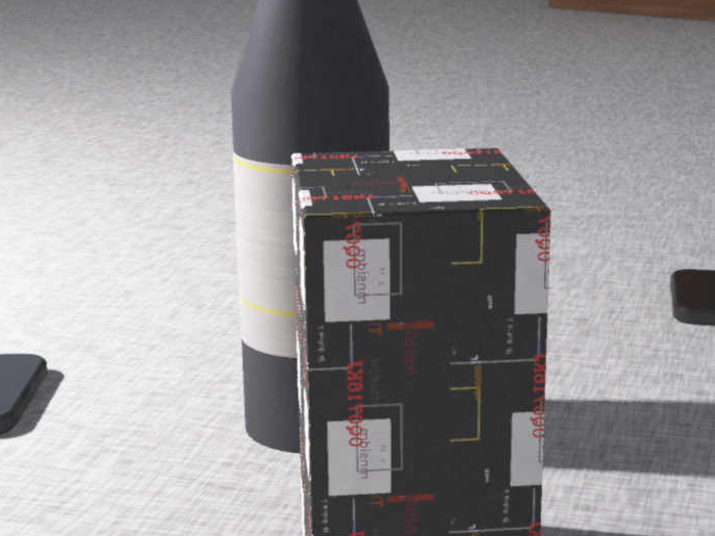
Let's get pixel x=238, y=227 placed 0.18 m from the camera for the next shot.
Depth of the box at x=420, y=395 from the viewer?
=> 0.39 m.
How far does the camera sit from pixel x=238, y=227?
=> 0.541 m.
